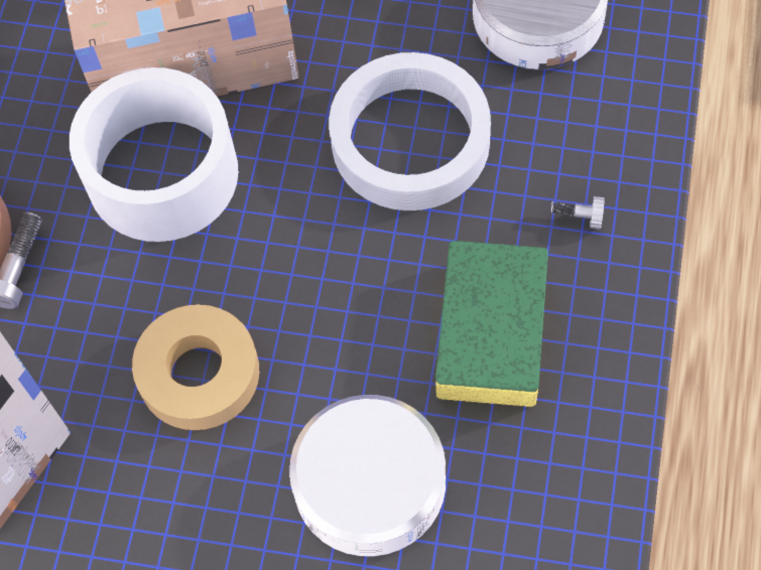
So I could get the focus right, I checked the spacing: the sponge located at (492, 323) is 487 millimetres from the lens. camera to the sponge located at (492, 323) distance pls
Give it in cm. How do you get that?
Distance = 48.7 cm (as stated)
Answer: 48.7 cm
